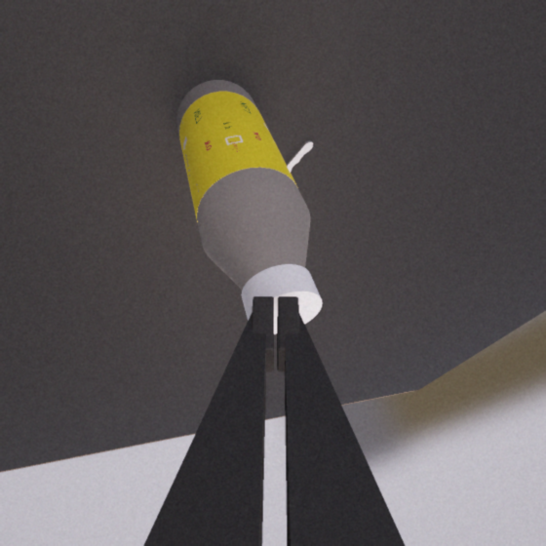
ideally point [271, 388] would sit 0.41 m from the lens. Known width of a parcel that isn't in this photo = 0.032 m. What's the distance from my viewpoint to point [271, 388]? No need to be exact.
0.66 m.
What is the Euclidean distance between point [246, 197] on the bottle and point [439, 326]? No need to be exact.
0.63 m.
